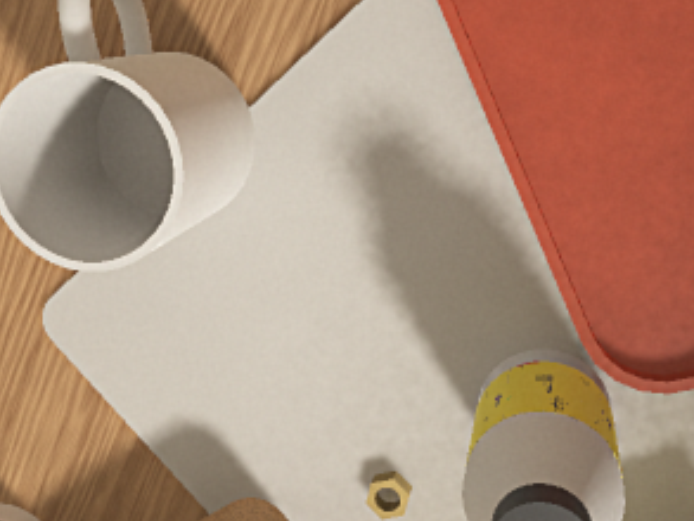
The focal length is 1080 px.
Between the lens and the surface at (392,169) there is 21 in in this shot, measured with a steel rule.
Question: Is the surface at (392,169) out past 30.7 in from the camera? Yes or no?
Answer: no

